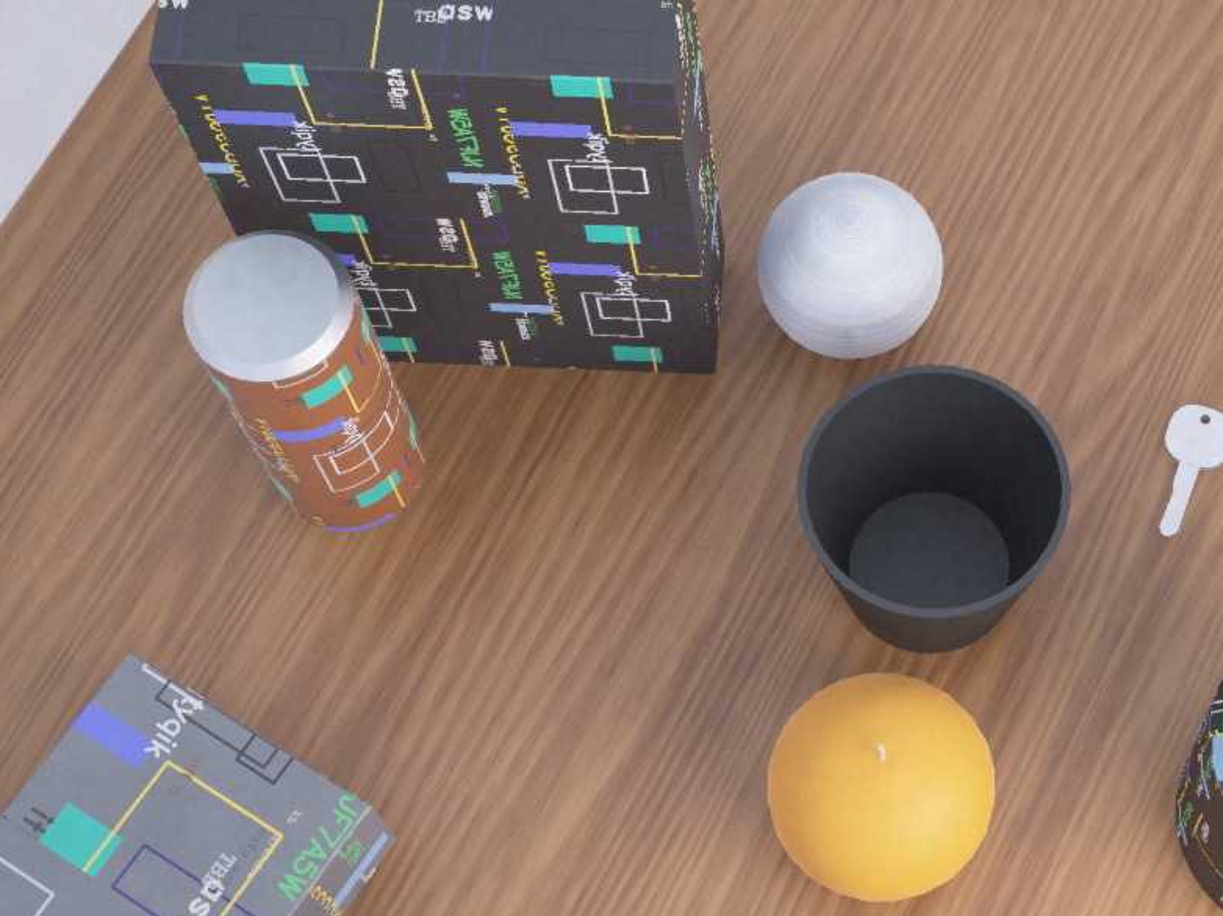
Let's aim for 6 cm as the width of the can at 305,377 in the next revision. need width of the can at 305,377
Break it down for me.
Distance ~ 77.1 cm
Endpoints: (237, 416), (379, 345)
Span in pixels = sqrt((379 - 237)**2 + (416 - 345)**2) = 159 px
Focal length ~ 2410 px
Physical span = distance * span in pixels / focal length = 77.1 * 159 / 2410 = 5.1 cm
